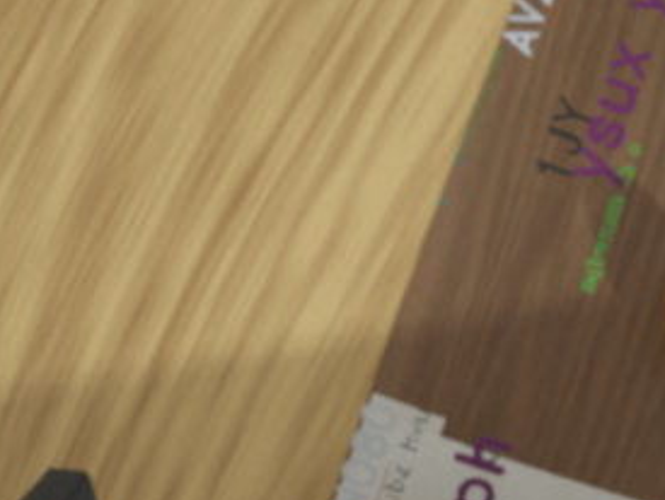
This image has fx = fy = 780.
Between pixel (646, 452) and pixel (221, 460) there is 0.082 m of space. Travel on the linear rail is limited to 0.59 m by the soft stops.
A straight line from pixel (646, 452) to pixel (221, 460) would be 0.082 m long.
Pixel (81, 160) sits 0.154 m from the camera.
